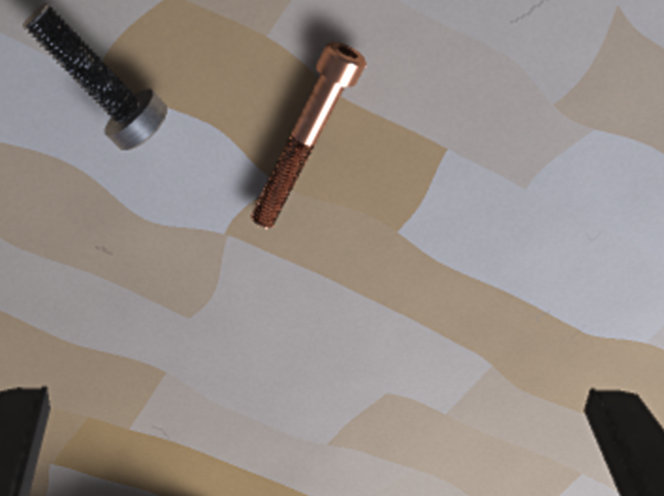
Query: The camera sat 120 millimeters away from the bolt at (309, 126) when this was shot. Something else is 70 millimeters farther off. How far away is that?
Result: Going by the figure you gave, it's 190 millimeters.
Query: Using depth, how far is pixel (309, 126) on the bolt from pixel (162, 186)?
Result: 24 millimeters
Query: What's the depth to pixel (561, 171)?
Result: 135 millimeters.
